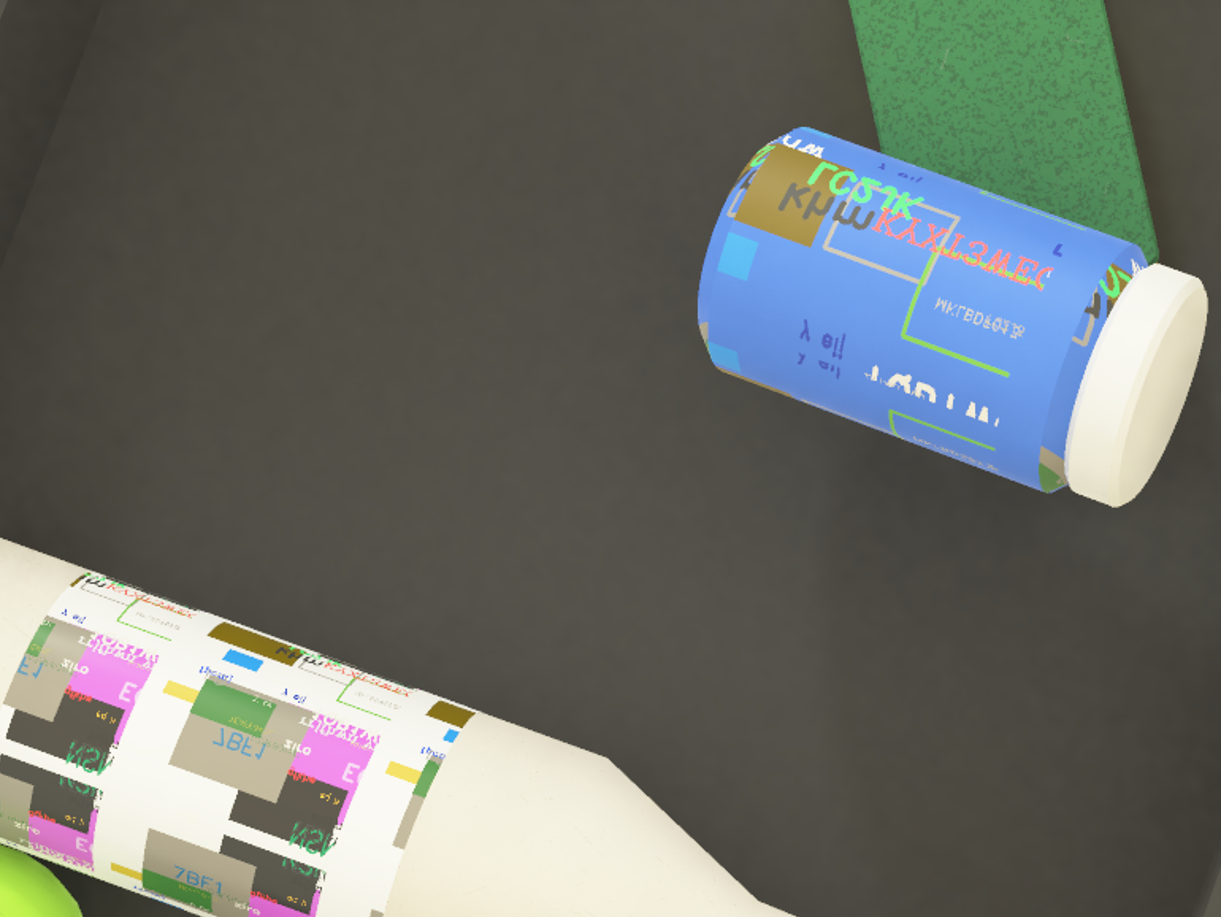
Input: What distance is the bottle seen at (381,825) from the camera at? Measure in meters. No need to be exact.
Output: That's 0.94 metres.
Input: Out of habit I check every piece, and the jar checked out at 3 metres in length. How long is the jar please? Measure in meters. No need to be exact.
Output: 3 metres can't be right. It looks like about 0.13 metres.
